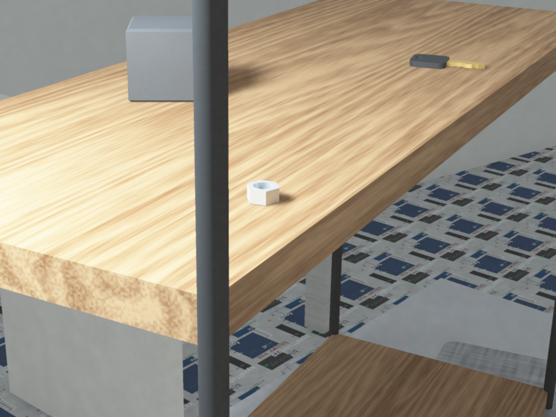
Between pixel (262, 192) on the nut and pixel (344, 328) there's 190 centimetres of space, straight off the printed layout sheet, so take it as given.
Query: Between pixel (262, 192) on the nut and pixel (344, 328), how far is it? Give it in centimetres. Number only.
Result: 190
